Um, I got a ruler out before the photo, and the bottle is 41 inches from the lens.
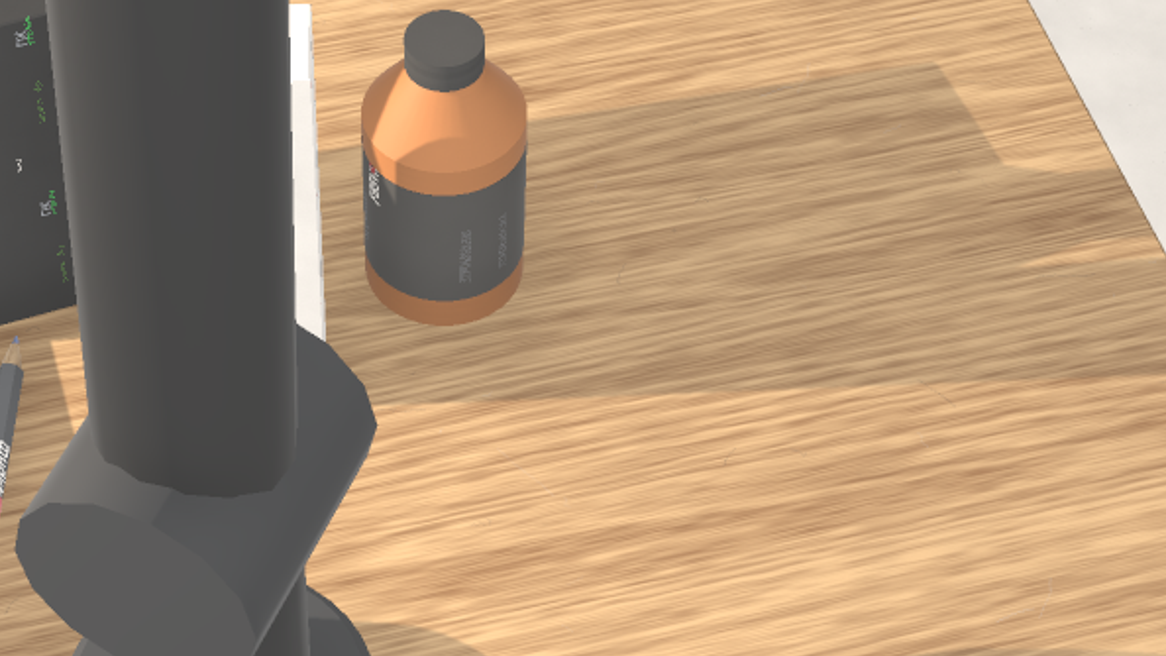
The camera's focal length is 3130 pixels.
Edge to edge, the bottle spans 2 inches.
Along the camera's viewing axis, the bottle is 41 inches out.
